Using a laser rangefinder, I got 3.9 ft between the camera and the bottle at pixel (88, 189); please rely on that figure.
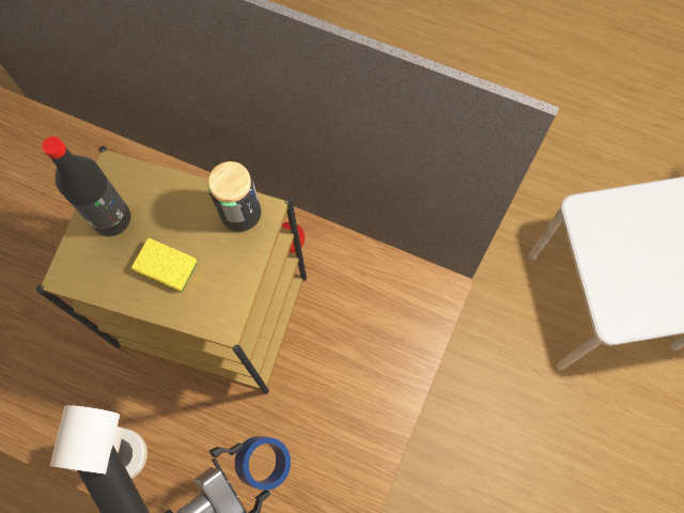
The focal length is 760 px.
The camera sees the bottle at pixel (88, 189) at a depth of 3.9 ft.
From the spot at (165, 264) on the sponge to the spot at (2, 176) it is 2.8 ft.
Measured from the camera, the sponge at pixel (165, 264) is 4.3 ft away.
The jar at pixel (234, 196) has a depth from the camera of 4 ft.
